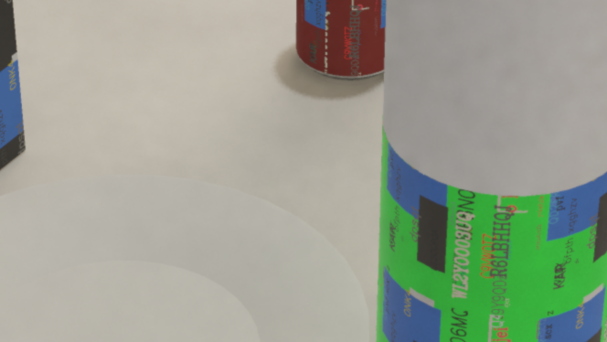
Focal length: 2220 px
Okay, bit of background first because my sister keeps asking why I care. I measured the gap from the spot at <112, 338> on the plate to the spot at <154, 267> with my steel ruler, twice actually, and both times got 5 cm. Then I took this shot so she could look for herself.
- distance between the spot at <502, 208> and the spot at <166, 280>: 23.9 cm
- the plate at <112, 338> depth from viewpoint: 92.3 cm
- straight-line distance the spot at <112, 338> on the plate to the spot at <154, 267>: 5 cm
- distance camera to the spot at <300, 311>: 92.7 cm
